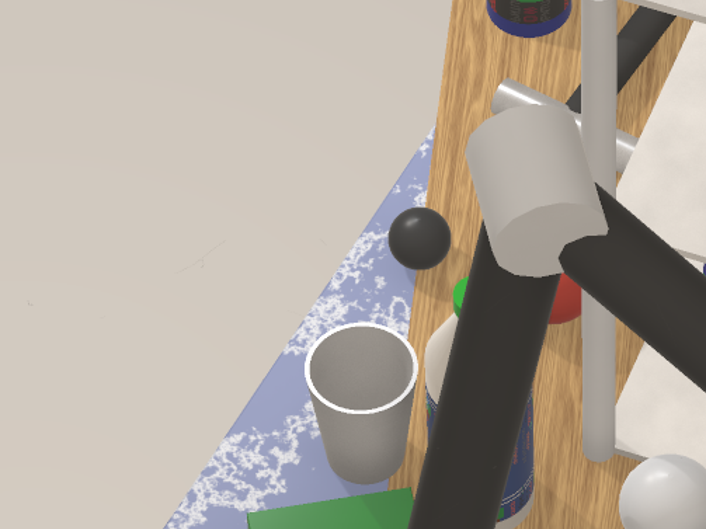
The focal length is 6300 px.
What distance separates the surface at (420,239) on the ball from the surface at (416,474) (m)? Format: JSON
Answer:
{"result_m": 0.17}
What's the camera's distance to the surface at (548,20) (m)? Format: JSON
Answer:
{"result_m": 4.36}
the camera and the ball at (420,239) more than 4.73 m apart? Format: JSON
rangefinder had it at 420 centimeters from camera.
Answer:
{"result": false}
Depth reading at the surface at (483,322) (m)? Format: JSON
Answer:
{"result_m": 3.43}
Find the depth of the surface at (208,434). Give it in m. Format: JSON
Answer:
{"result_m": 5.15}
